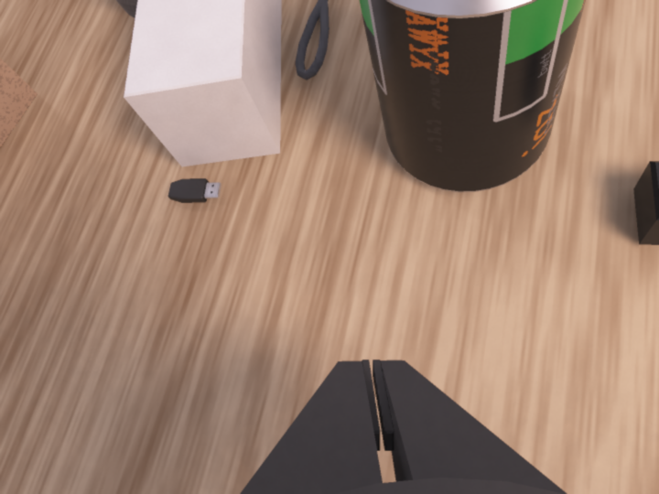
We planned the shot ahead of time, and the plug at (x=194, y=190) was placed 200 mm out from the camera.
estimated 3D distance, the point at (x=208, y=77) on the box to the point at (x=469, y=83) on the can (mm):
78
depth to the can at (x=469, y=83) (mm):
132
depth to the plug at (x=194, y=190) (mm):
200
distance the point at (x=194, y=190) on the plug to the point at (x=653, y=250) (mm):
146
